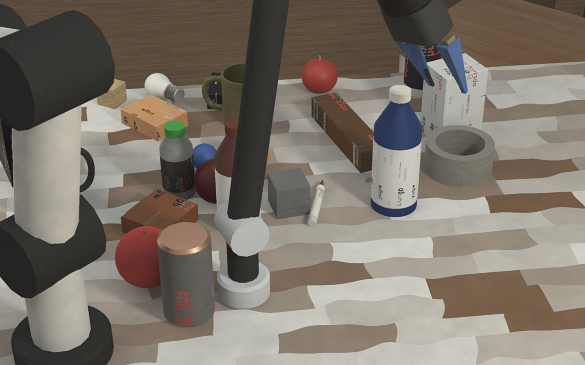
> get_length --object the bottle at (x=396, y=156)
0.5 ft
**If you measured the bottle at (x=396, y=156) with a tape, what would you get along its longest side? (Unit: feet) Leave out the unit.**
0.5

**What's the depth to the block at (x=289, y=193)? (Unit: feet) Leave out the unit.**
3.9

